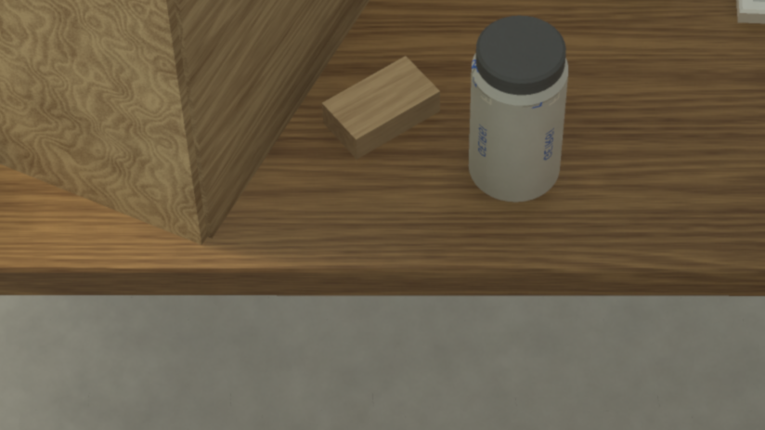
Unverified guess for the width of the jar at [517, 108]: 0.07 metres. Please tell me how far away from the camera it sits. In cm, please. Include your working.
Real span ≈ 5.8 cm
Opposite edges: (471, 107), (565, 110)
Span in pixels = √((565 - 471)² + (110 - 107)²) = 94 px
Focal length ≈ 2040 px
Depth = focal length × real span / span in pixels = 2040 × 5.8 / 94 = 125.9 cm
